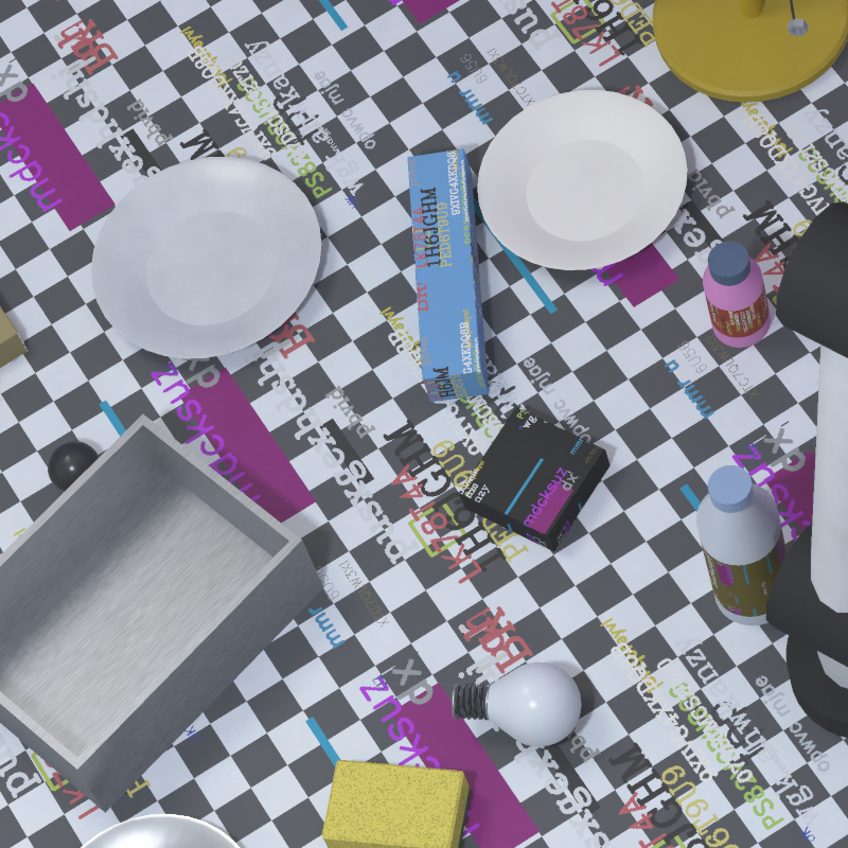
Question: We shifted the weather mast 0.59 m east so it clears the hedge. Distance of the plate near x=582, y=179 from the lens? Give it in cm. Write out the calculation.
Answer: Actual size ≈ 16.0 cm
Edges: (478, 180), (686, 180)
Apparent size = 686 − 478 = 208 px
Focal length ≈ 3850 px
Distance from the camera = focal length × actual size / apparent size = 3850 × 16.0 / 208 = 296.2 cm
